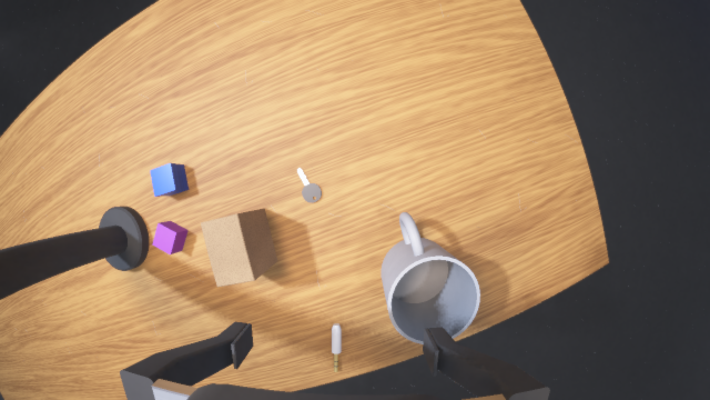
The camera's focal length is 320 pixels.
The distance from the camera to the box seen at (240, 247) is 0.29 m.
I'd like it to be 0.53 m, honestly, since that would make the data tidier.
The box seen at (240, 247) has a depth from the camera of 0.29 m.
